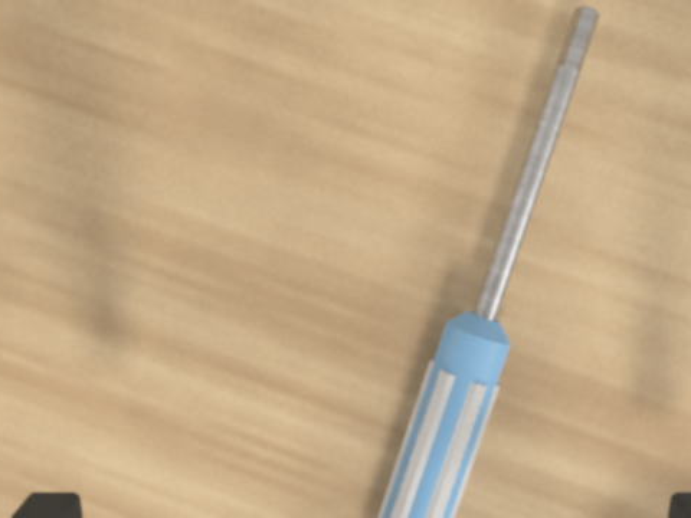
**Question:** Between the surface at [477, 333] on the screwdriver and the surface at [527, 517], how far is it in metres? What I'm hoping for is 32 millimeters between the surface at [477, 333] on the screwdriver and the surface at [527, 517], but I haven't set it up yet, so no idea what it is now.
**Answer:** 0.038 m.

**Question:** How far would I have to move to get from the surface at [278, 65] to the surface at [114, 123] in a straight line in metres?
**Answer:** 0.032 m.

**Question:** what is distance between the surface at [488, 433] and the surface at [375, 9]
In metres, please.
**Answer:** 0.077 m.

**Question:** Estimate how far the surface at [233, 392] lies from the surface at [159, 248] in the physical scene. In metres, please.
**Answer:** 0.03 m.

